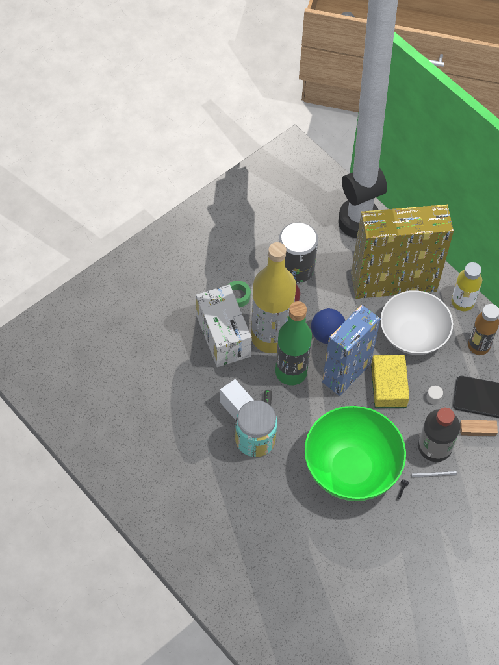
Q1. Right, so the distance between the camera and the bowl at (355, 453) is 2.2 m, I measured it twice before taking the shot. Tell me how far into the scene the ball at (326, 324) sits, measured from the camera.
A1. 2.26 m.

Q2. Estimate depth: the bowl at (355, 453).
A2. 2.2 m.

